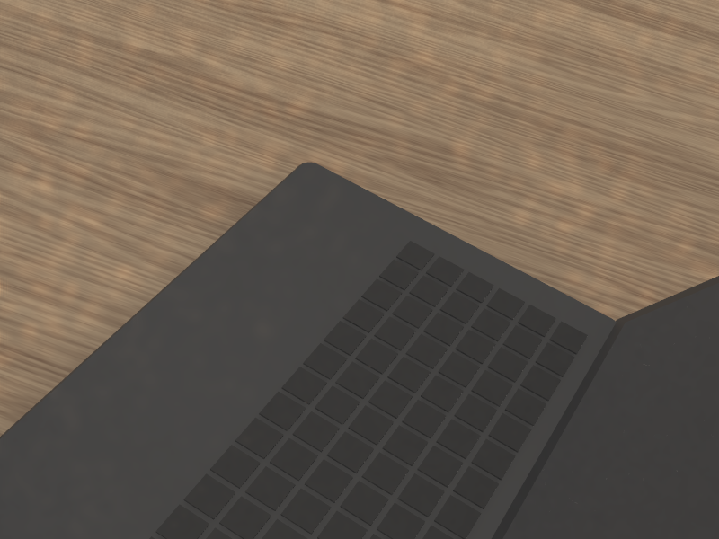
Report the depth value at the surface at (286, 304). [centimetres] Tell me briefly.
It's 52.9cm away.
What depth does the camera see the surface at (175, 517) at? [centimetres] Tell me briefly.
About 43.5cm.
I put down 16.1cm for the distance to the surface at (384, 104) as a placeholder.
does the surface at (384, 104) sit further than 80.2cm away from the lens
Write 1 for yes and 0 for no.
0
